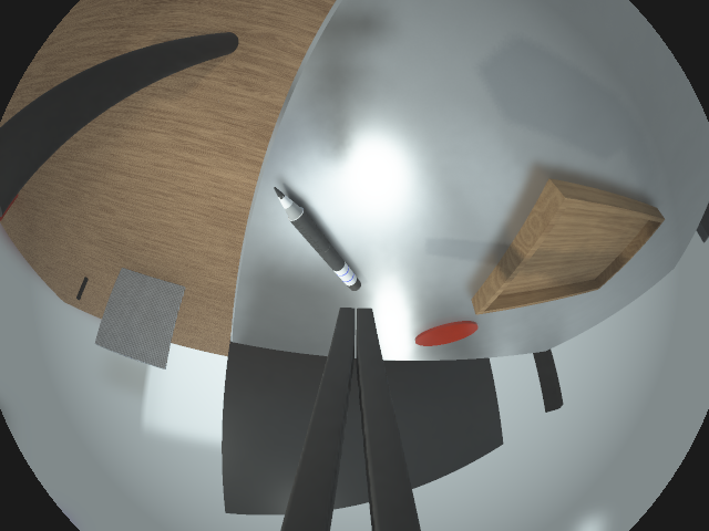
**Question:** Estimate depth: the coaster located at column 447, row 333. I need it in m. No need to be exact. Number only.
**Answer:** 0.32

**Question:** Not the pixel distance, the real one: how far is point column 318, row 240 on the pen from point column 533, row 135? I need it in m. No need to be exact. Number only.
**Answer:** 0.13

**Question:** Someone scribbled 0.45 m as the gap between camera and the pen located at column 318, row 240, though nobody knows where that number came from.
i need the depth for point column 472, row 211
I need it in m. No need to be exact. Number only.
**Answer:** 0.13

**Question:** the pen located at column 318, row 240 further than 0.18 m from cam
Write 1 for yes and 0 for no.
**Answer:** 0

